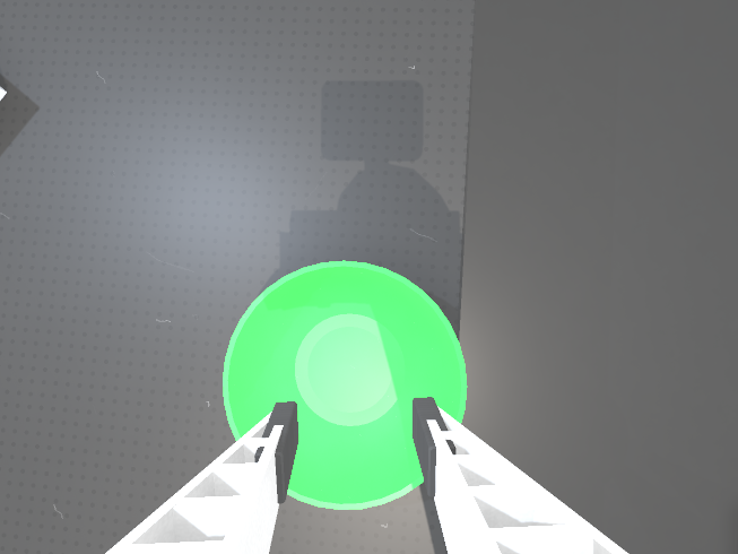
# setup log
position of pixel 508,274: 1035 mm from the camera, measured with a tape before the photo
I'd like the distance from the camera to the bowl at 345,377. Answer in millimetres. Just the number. 235
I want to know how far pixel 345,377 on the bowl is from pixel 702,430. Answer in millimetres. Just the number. 1218
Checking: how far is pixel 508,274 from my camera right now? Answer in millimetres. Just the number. 1035
